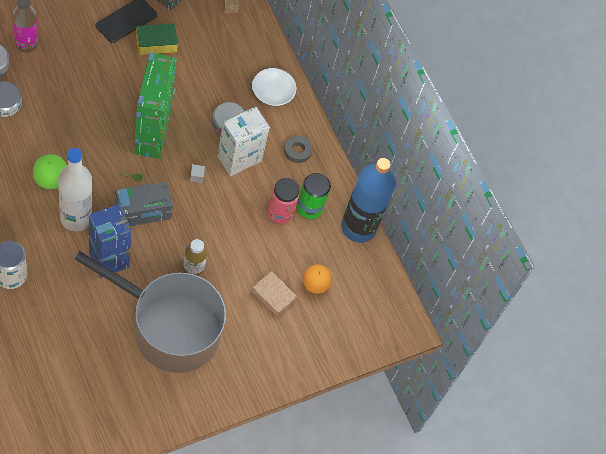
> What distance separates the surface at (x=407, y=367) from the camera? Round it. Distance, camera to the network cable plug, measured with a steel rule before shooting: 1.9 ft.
12 ft
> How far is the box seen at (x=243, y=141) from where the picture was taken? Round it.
10 ft
